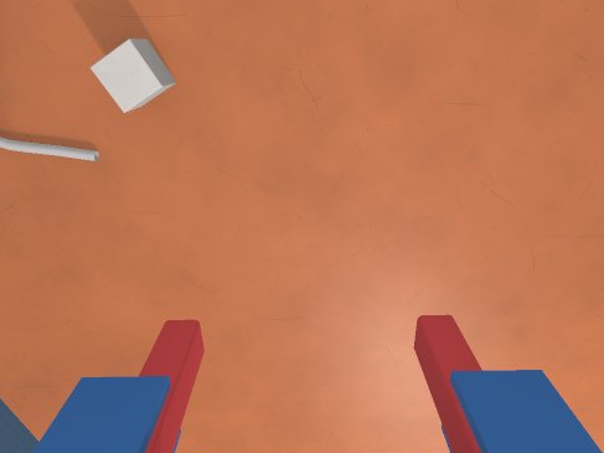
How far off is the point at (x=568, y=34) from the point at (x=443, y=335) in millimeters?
224 mm
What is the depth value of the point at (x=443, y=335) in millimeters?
104 mm
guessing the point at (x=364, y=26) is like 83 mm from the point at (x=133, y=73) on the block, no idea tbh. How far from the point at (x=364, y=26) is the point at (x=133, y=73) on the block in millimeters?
133 mm
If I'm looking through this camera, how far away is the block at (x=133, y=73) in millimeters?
212 mm
